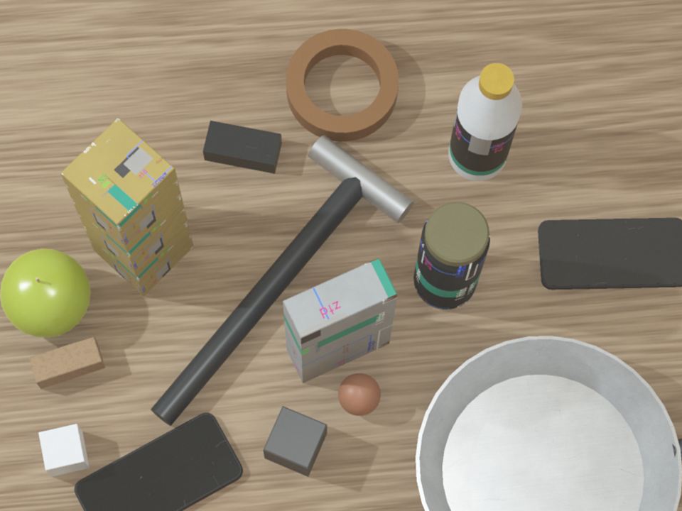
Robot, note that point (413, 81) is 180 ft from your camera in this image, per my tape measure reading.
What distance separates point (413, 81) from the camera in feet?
It looks closer to 5 ft, so I'd double-check that 180 ft.
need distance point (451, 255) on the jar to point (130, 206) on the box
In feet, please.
approximately 1 ft
